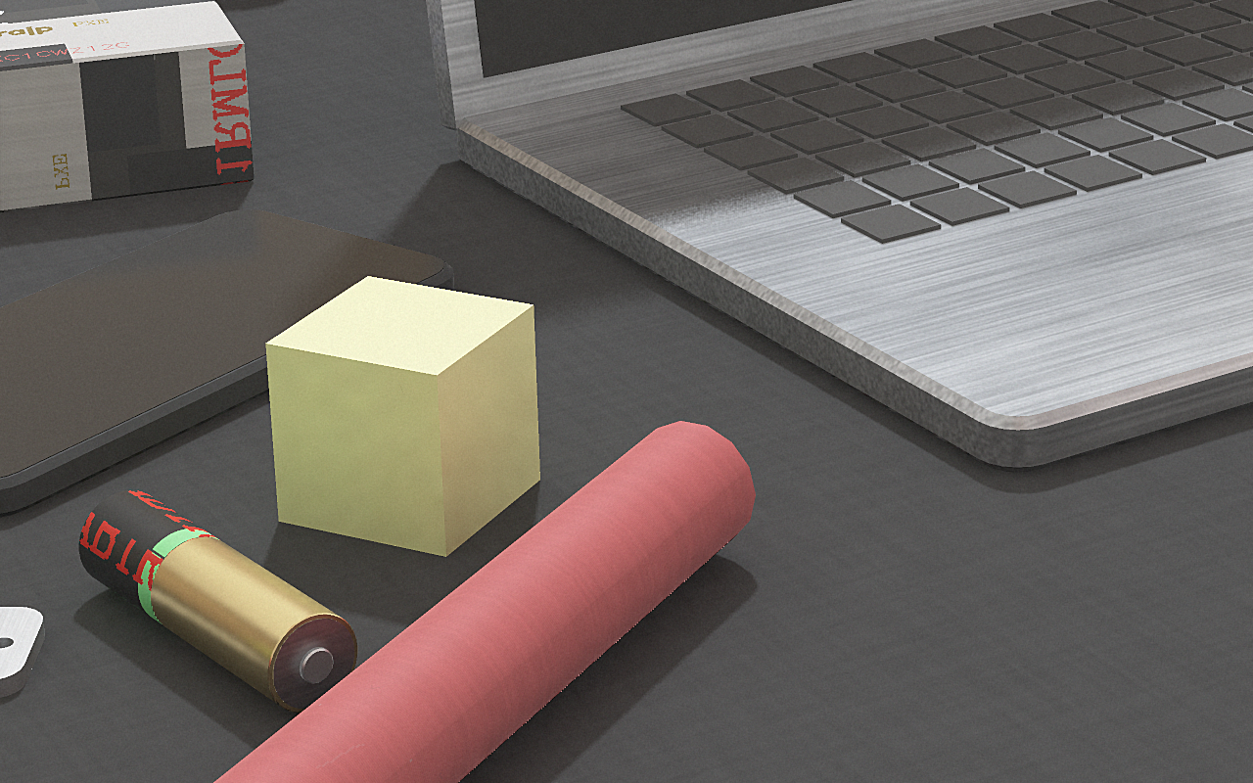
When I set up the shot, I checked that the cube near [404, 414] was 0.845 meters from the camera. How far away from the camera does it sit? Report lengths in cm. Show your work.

Depth ≈ 84.5 cm (your figure)
Answer: 84.5 cm
